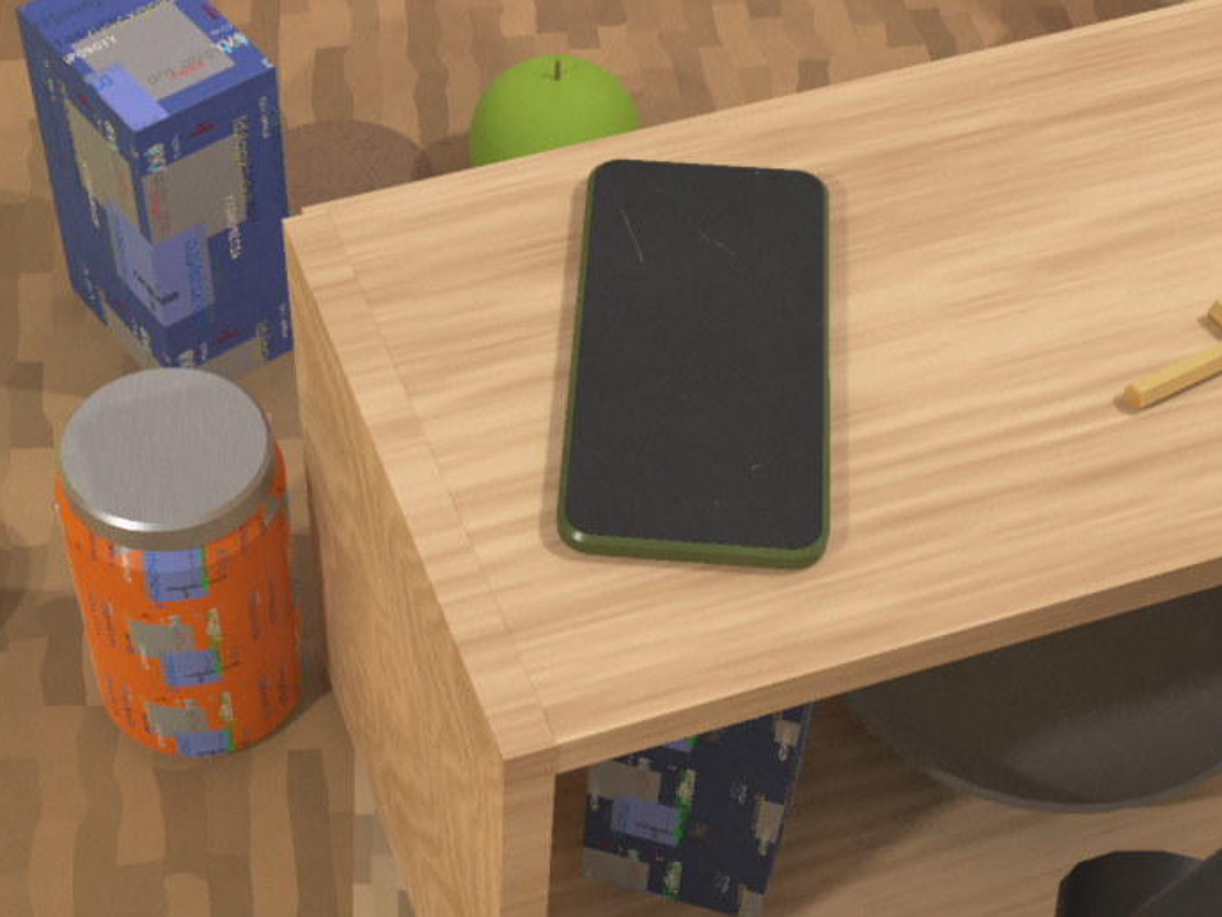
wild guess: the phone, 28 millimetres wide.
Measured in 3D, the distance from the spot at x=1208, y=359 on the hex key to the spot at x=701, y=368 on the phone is 148 millimetres.
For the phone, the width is 75 millimetres.
